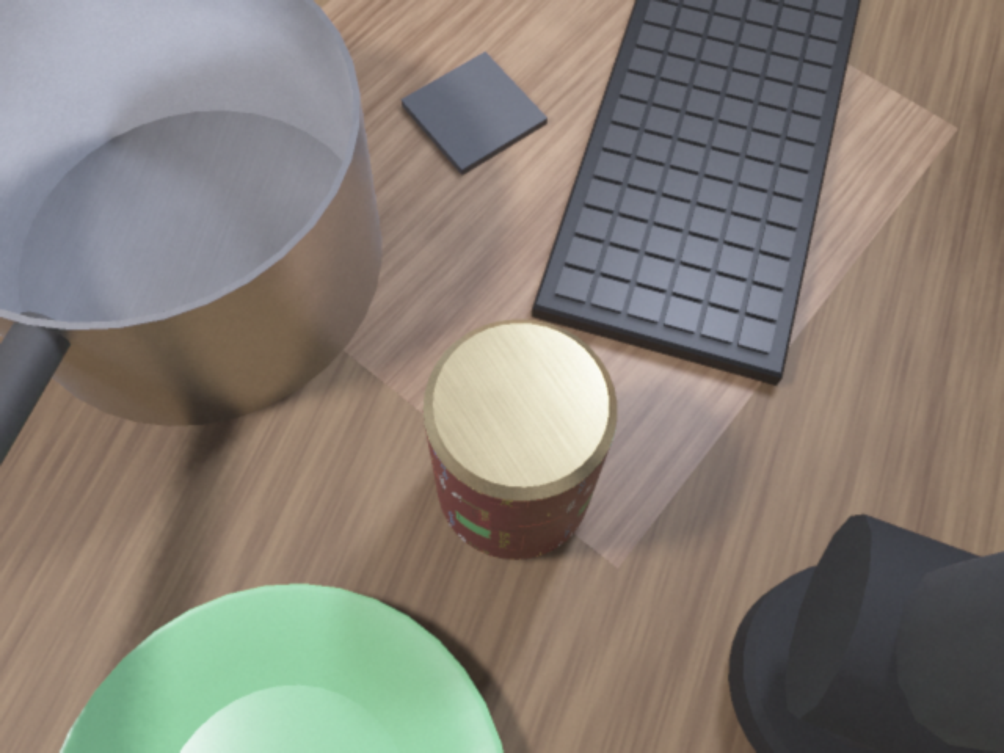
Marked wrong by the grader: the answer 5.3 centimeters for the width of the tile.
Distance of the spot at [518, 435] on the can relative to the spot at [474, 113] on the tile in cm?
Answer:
25.4
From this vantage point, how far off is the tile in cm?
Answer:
53.1
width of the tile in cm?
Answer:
6.1
